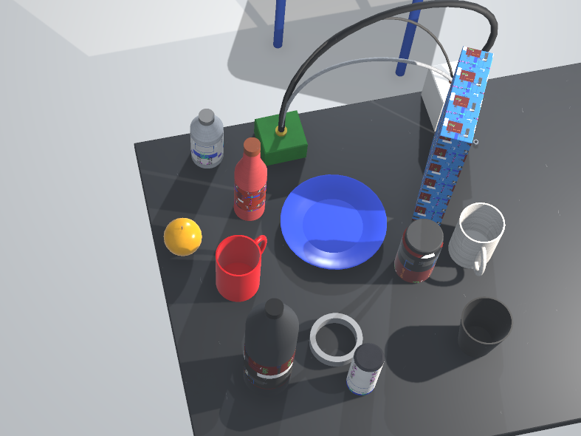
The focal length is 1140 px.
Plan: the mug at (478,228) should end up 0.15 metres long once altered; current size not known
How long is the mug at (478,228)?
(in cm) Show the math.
Distance from the camera: about 212.8 cm
Edge pixels: (461, 266), (490, 204)
Size in pixels = sqrt((490 - 461)^2 + (266 - 204)^2) = 68 px
Real size = distance from the camera * size in pixels / focal length = 212.8 * 68 / 1140 = 12.7 cm
